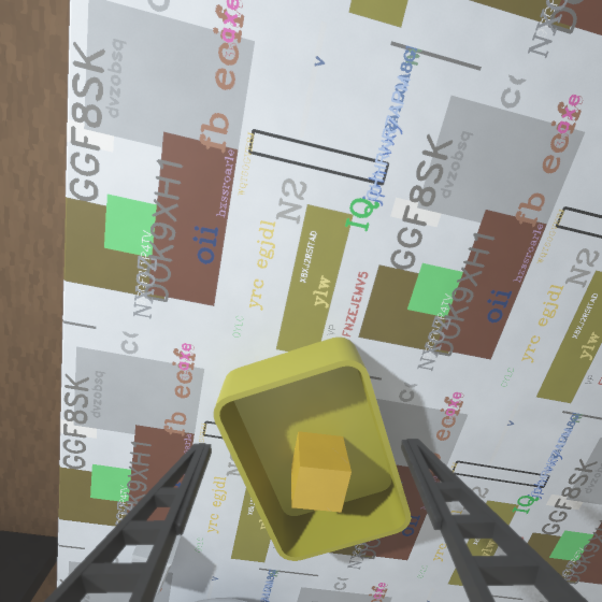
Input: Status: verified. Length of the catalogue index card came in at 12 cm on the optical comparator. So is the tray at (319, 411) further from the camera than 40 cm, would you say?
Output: no
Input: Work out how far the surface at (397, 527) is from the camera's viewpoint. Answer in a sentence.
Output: It's about 25 cm away.
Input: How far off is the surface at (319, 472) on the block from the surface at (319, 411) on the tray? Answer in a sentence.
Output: I'd say 4 cm.
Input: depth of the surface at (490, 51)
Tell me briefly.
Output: Approximately 20 cm.
